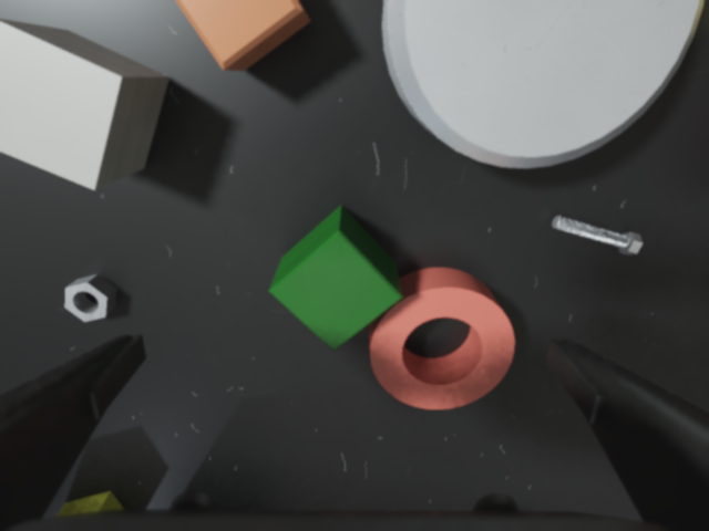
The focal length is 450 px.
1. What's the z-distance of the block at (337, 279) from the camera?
6 in
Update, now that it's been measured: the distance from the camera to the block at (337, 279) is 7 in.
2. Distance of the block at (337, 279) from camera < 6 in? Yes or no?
No
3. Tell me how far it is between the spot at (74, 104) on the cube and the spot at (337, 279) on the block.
4 in
